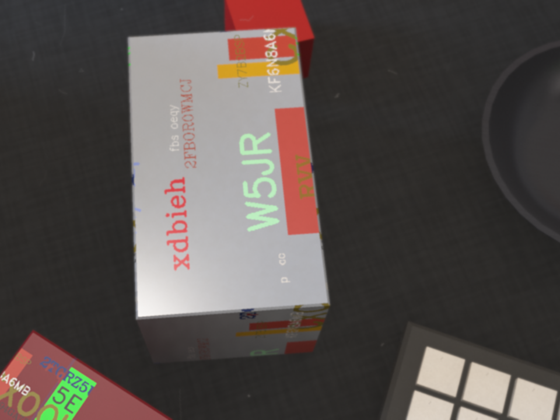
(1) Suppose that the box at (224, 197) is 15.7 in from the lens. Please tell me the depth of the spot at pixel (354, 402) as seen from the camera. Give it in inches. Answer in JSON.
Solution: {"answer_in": 17.9}
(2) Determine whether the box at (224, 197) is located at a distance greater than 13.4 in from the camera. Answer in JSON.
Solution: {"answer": true}
